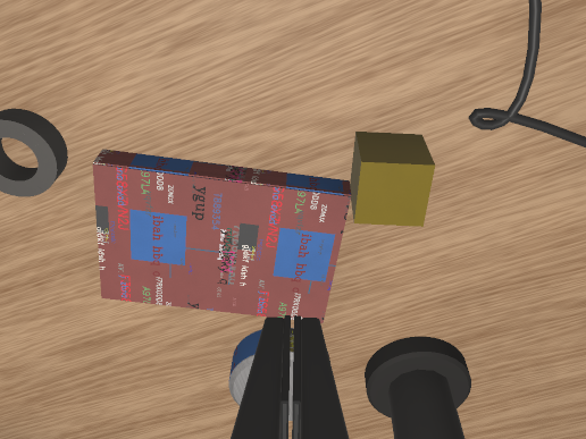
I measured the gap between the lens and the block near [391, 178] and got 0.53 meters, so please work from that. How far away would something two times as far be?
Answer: 1.06 meters
